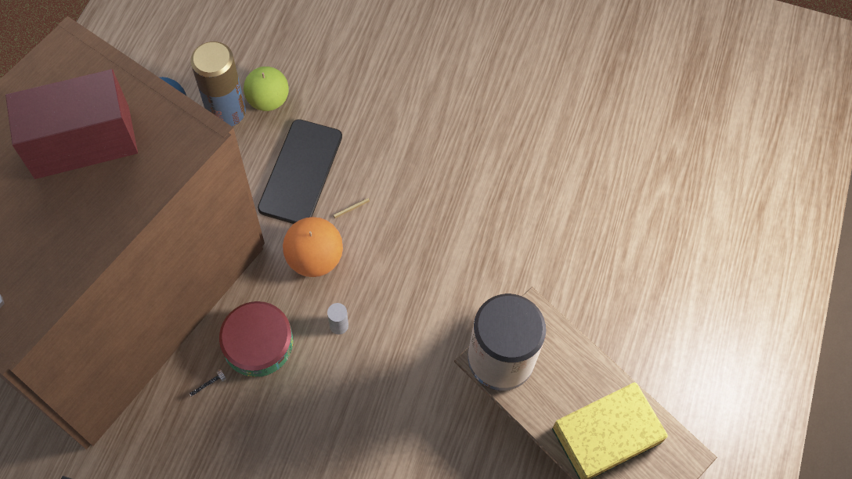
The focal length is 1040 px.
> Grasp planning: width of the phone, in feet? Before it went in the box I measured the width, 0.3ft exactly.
0.3ft
